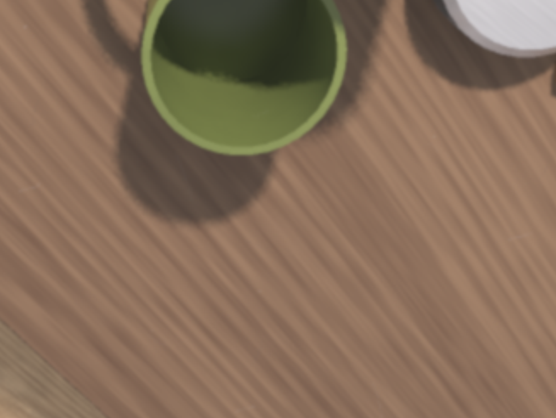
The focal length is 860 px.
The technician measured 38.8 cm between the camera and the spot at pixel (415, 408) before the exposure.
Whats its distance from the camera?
38.8 cm

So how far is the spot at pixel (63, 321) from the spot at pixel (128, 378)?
About 3.9 cm

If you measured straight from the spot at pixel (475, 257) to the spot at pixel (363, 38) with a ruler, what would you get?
About 10.5 cm

